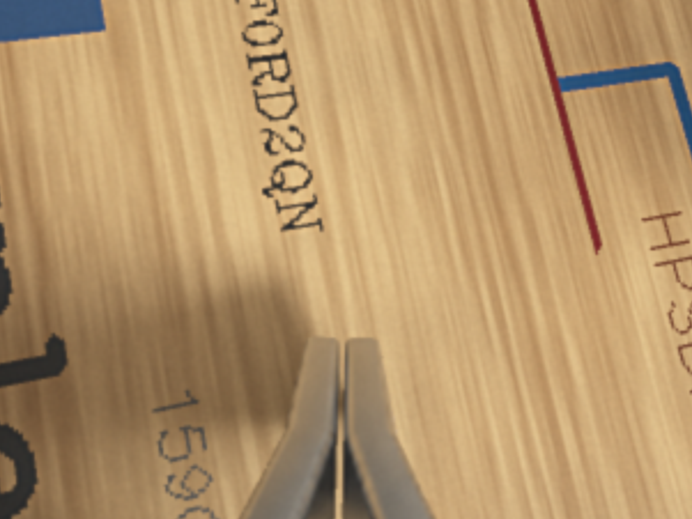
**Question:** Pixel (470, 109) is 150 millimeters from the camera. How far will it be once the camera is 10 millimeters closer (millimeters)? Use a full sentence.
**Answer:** That would be 140 millimeters.

